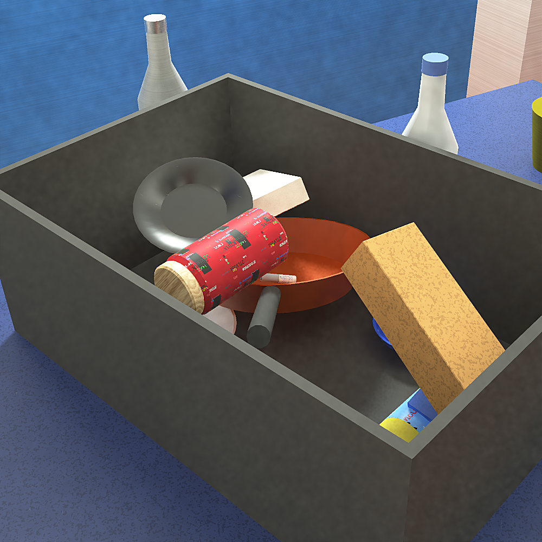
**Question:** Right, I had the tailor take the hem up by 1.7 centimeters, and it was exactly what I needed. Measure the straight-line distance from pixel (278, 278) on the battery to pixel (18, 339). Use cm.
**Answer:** 34.1 cm

